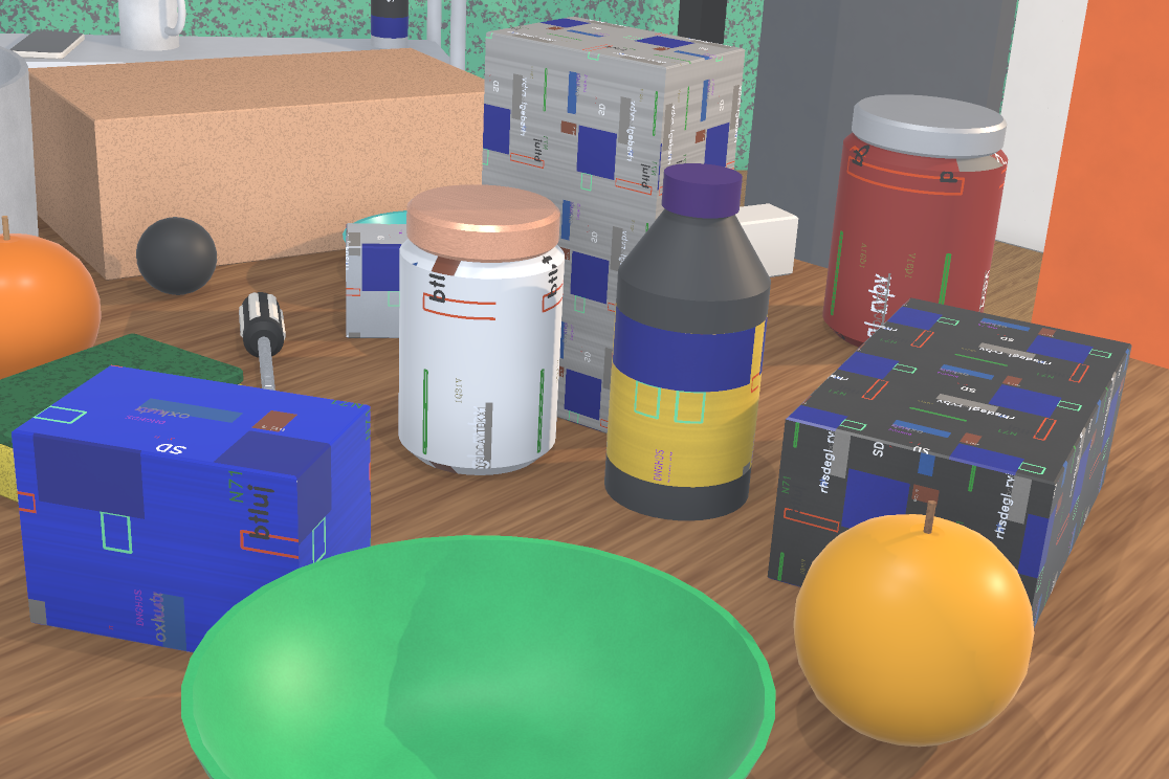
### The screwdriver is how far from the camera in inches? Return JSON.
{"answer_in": 28.9}

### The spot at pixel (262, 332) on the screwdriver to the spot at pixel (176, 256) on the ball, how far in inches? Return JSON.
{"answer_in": 3.5}

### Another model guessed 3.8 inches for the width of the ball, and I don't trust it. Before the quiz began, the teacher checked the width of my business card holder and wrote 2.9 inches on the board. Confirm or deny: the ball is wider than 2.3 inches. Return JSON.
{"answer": false}

